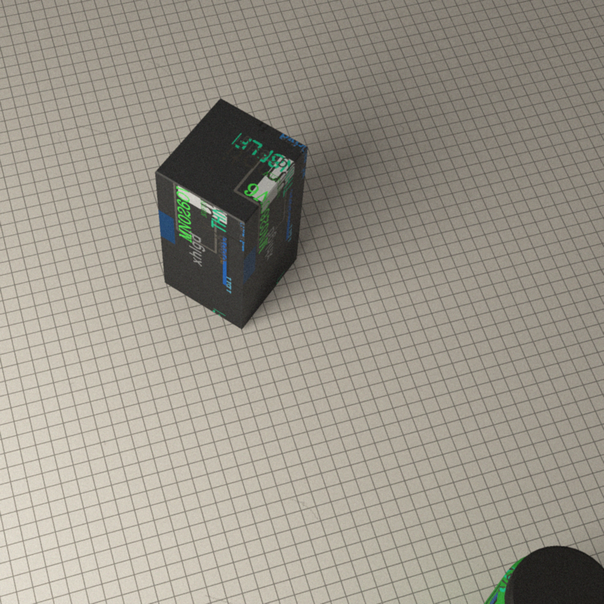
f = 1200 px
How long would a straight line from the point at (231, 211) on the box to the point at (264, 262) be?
Straight line: 0.083 m.
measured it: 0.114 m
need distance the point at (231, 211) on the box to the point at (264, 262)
I get 0.114 m.
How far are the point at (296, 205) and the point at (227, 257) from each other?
Straight line: 0.087 m.
